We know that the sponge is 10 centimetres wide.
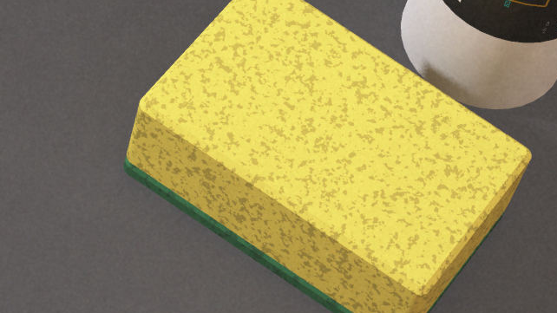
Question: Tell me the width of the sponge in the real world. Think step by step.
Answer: Physical span = 10.0 cm (given)
There's nothing to calculate: the width is 10.0 cm.
